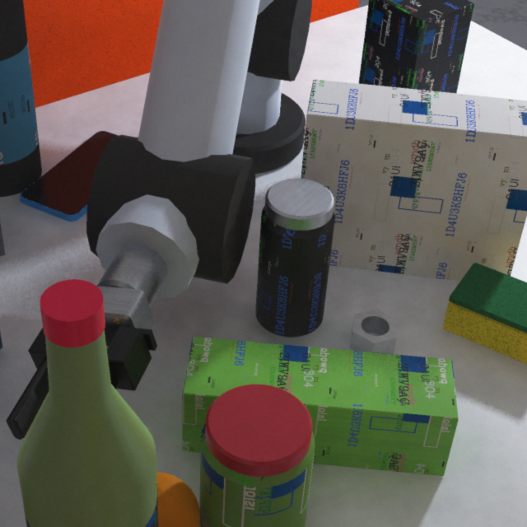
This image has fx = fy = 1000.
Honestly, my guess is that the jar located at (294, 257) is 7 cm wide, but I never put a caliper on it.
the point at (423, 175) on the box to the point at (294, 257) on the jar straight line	15.2 cm
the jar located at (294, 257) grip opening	5.9 cm
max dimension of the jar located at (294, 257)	14.1 cm
